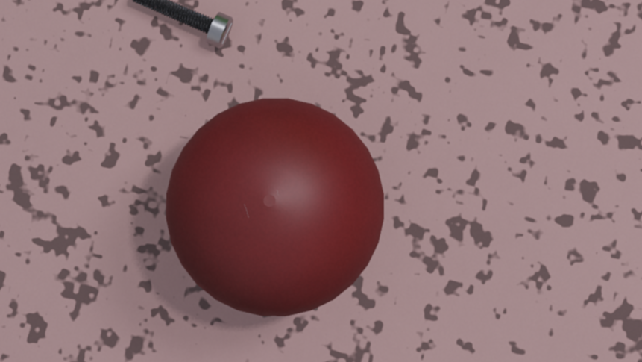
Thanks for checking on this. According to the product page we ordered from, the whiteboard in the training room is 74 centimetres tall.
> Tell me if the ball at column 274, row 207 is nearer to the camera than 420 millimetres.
Yes
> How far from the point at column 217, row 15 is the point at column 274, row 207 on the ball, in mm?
About 77 millimetres
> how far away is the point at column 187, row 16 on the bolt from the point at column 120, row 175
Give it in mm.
About 49 millimetres
